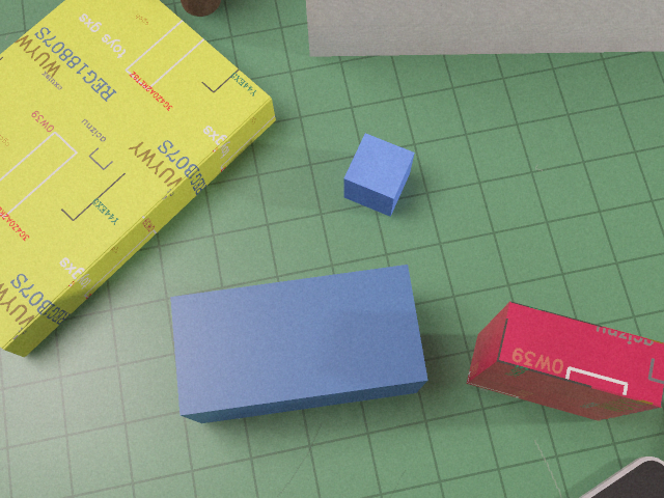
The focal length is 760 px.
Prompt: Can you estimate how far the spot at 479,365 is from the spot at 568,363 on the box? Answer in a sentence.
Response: It's about 2.3 inches.

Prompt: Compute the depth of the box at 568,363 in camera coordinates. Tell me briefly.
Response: About 13 inches.

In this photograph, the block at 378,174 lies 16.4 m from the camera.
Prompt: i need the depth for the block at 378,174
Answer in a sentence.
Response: Roughly 16.4 inches. The 16.4 m figure must have the wrong number or unit.

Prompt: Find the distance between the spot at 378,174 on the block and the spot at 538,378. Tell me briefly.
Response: 5.6 inches

